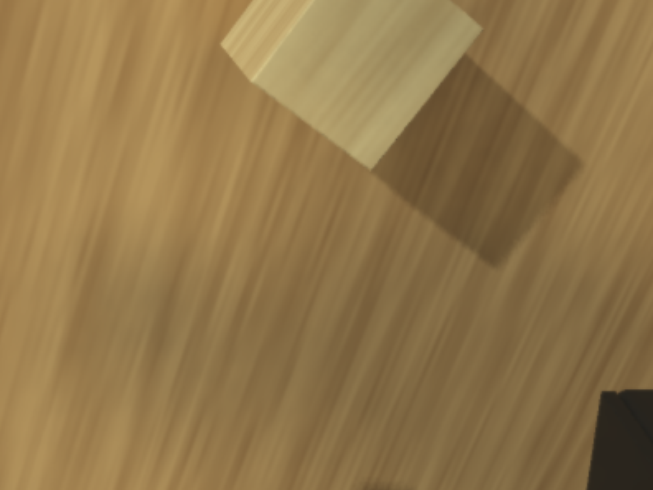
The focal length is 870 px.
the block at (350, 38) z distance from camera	6in.
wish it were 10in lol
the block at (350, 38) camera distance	6in.
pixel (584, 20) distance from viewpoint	8in.
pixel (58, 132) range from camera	7in.
